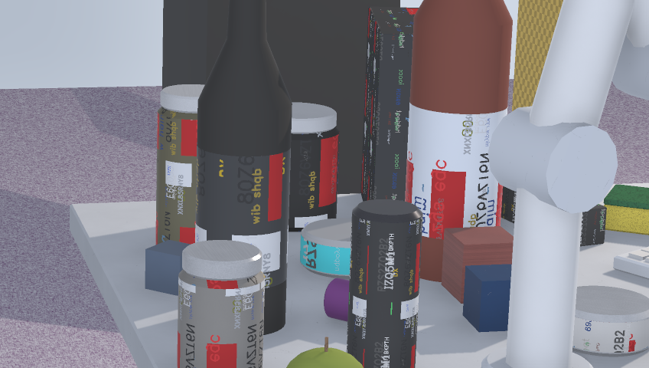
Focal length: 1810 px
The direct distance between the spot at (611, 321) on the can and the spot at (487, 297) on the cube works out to 11 centimeters.
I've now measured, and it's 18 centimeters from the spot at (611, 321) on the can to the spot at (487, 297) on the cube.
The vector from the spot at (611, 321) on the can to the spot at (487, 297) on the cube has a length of 18 centimeters.
